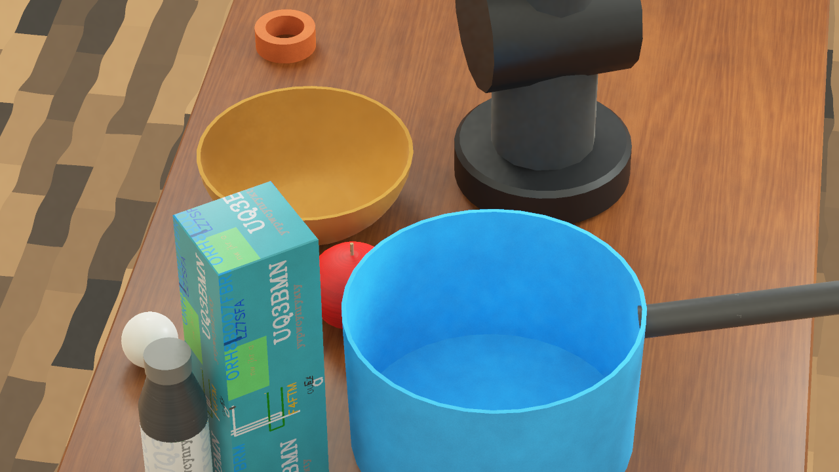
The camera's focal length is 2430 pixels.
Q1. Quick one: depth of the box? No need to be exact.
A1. 1.5 m

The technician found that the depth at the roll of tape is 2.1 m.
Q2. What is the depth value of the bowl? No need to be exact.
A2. 2 m

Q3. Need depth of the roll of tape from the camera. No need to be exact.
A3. 2.1 m

